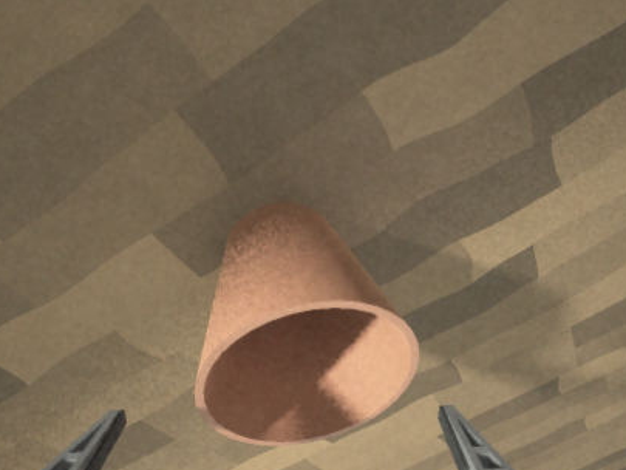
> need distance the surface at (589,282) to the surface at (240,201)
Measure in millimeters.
I'd say 254 mm.
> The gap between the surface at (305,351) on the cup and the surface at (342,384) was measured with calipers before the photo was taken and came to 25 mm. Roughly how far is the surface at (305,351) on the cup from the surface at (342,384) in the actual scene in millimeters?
No need to estimate: it's 25 mm.
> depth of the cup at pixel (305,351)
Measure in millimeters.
Depth: 194 mm.
